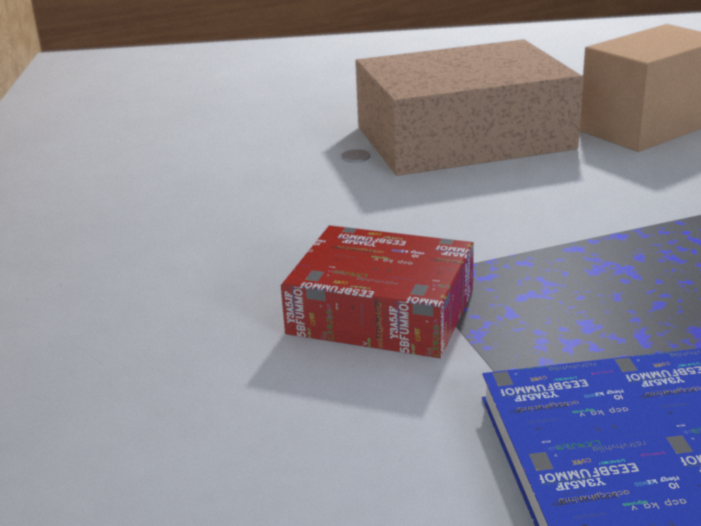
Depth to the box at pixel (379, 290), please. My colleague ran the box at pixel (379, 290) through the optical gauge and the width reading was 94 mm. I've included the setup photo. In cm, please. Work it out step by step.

True size = 9.4 cm, as given
Edge pixels: (289, 274), (467, 301)
Apparent size = √((467 - 289)² + (301 - 274)²) = 180 px
Focal length ≈ 970 px
Distance = focal length × true size / apparent size = 970 × 9.4 / 180 = 50.7 cm
